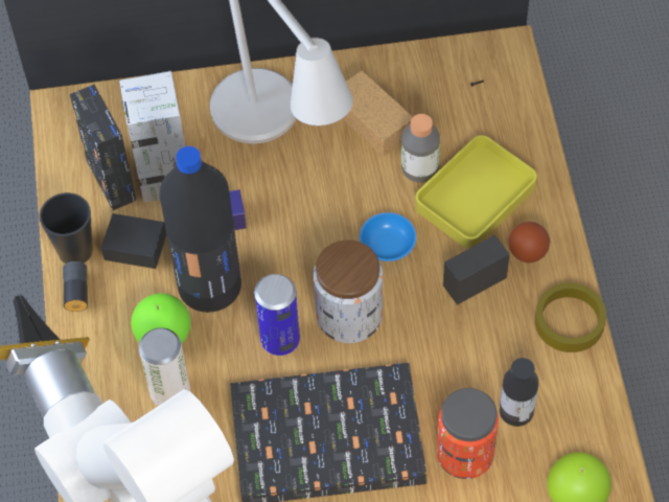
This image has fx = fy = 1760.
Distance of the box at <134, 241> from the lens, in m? The depth is 2.41 m.
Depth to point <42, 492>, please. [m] Around 3.12 m.
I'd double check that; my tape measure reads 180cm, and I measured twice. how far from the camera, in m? 1.8 m, as you mentioned.
